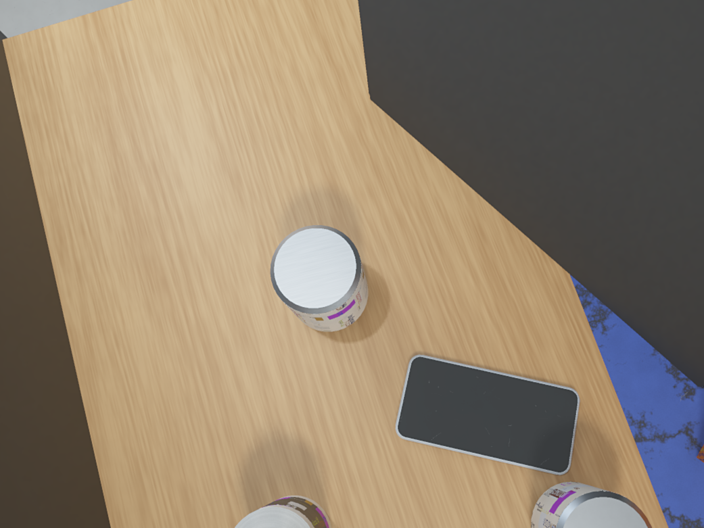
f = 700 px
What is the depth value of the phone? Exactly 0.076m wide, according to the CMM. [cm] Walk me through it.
Actual size ≈ 7.6 cm (as stated)
Edge pixels: (480, 456), (499, 372)
Apparent size = sqrt((499 - 480)^2 + (456 - 372)^2) = 86 px
Depth = focal length * actual size / apparent size = 700 * 7.6 / 86 = 61.9 cm
